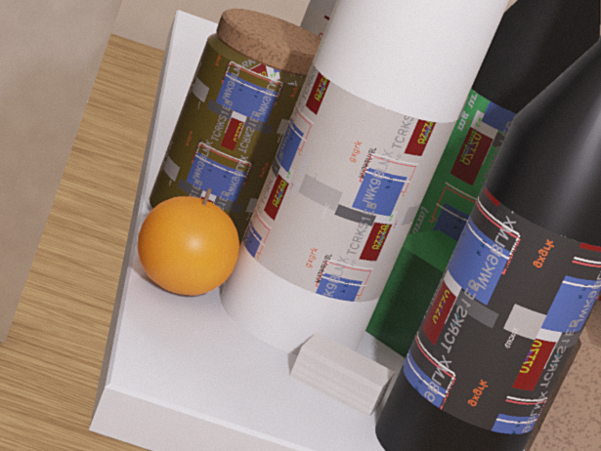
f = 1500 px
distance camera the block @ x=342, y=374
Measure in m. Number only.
0.828
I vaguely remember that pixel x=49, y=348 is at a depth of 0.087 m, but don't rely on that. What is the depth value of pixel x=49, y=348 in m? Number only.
2.397
